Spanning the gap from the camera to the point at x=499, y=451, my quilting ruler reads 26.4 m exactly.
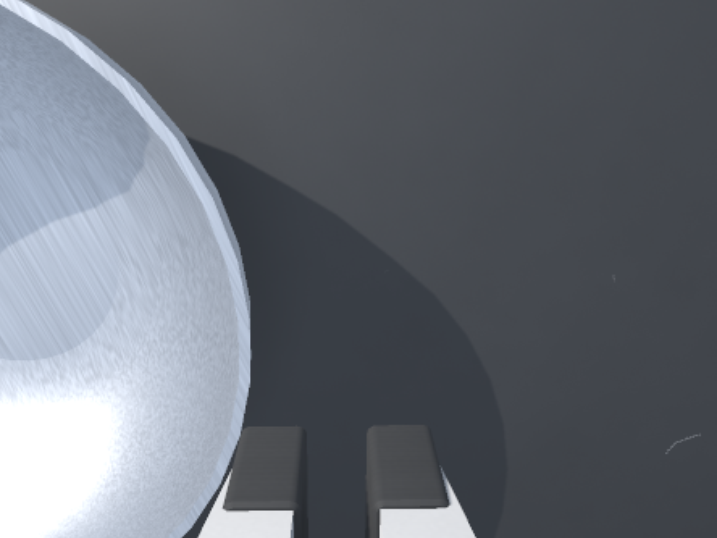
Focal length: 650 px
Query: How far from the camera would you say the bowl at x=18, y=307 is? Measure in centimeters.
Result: 23.9 cm
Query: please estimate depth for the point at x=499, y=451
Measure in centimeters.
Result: 26.4 m can't be right. It looks like about 26.4 cm.
